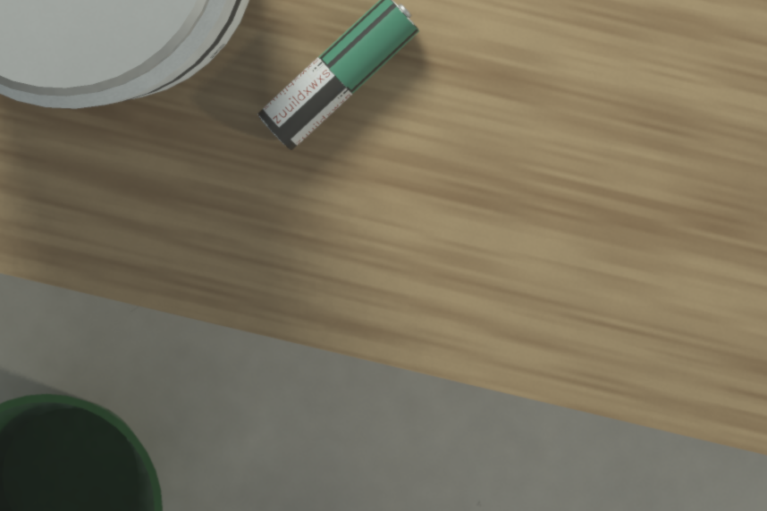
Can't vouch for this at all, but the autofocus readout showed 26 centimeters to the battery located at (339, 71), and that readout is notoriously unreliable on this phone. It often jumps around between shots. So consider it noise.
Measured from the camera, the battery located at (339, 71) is 76 centimeters away.
